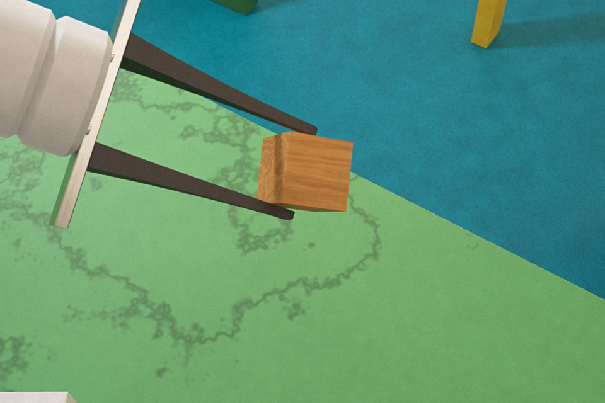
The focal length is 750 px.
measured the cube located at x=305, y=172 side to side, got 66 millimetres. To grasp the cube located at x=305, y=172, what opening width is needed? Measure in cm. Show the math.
Actual span = 6.6 cm, as given
There's nothing to calculate: the width is 6.6 cm.
